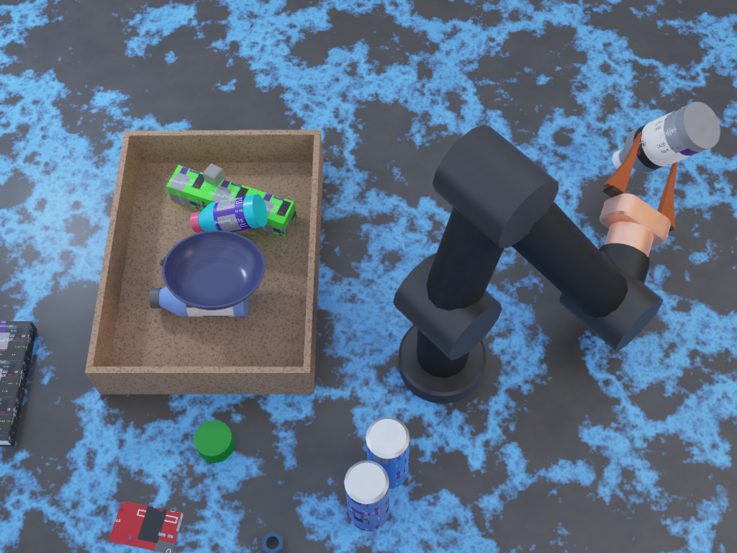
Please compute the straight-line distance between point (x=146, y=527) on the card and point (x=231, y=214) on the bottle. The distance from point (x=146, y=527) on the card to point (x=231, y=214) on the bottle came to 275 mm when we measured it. 275 mm
